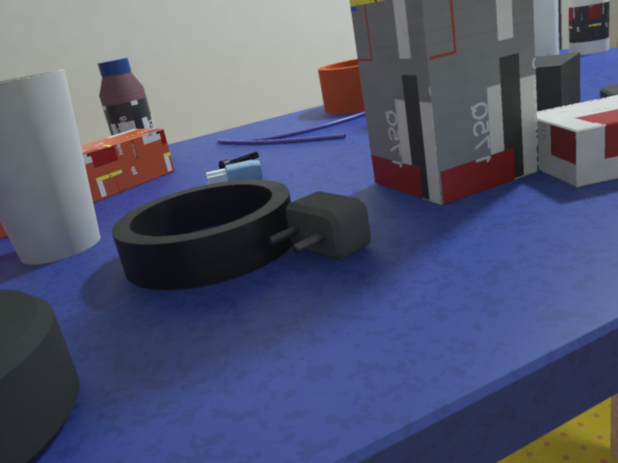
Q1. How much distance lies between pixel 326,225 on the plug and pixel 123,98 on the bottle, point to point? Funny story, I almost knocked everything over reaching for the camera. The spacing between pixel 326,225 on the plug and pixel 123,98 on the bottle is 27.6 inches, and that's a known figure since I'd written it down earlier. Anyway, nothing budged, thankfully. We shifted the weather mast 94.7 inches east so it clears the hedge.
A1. I'll go with the given 27.6 inches.

